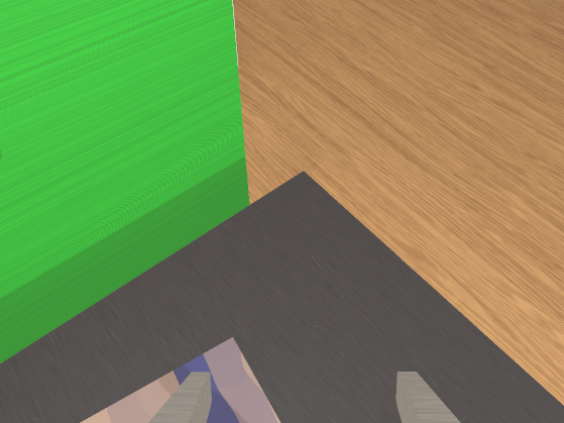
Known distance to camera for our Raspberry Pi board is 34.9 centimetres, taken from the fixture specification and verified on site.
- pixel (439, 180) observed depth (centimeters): 186.9
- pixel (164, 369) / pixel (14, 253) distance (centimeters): 32.9
